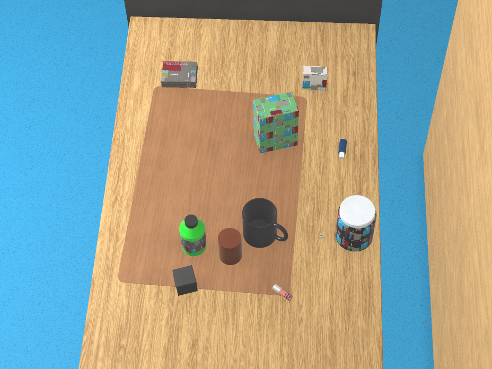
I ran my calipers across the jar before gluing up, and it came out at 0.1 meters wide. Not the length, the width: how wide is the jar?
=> 0.1 meters
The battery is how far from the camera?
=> Approximately 2.7 meters
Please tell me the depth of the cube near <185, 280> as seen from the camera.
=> Approximately 2.7 meters
